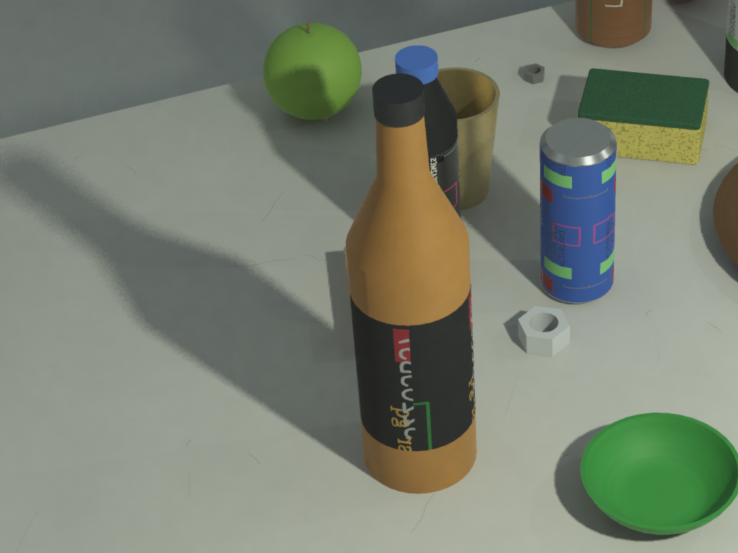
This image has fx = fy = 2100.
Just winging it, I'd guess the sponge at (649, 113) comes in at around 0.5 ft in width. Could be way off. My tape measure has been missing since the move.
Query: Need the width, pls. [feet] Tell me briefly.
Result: About 0.2 ft.
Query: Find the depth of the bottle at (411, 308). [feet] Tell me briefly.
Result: It's about 4.2 ft away.
